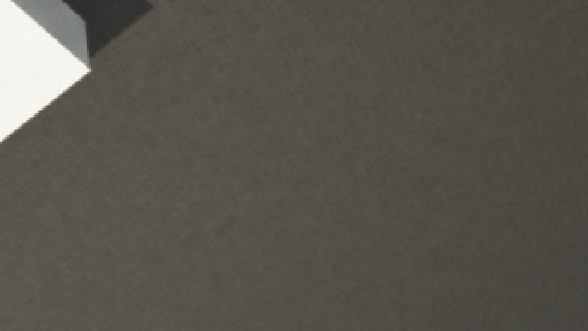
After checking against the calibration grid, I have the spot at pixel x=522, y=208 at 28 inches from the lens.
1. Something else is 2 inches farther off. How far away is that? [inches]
30 inches
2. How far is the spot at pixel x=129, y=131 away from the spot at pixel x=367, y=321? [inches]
approx. 13.3 inches
